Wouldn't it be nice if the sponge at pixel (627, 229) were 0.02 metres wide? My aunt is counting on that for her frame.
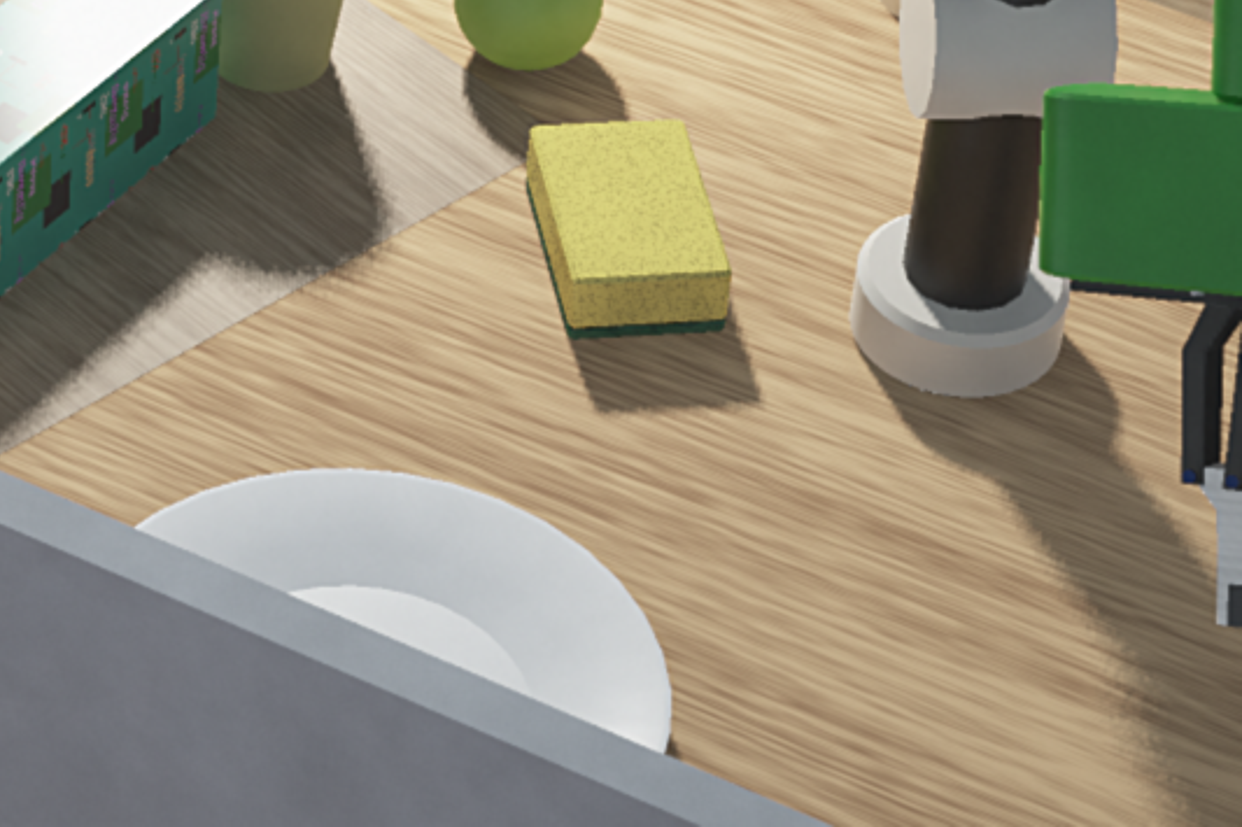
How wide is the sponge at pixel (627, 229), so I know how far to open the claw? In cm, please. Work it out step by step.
Depth: about 210.4 cm
Edge pixels: (539, 234), (716, 224)
Span in pixels = sqrt((716 - 539)^2 + (234 - 224)^2) = 177 px
Focal length: about 4990 px
True span = depth * span in pixels / focal length = 210.4 * 177 / 4990 = 7.5 cm
